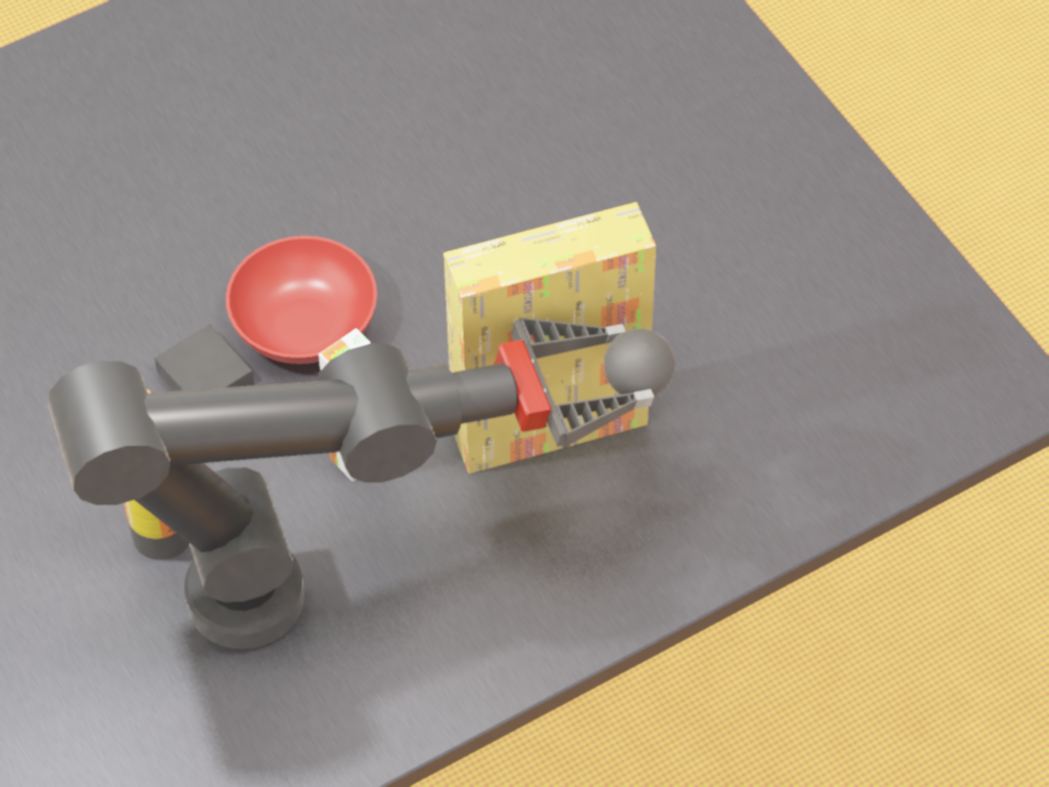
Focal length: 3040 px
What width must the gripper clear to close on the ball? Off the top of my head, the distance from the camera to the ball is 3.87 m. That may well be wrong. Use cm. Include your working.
Depth ~ 279.8 cm
Opposite edges: (605, 358), (675, 365)
Size in pixels = sqrt((675 - 605)**2 + (365 - 358)**2) = 70 px
Physical size = depth * size in pixels / focal length = 279.8 * 70 / 3040 = 6.4 cm
